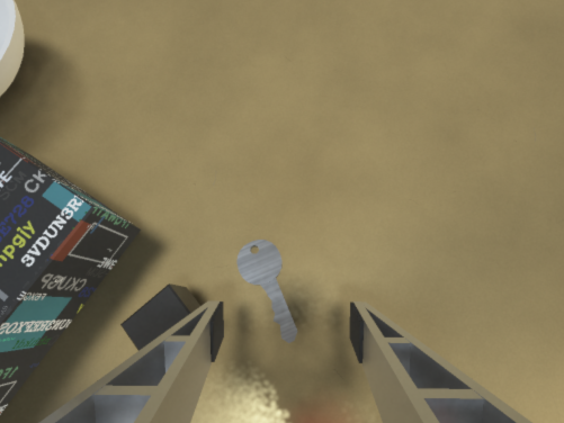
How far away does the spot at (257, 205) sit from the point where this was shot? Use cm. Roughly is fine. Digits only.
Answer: 16
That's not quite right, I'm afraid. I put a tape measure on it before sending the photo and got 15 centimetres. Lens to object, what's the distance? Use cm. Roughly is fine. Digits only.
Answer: 15
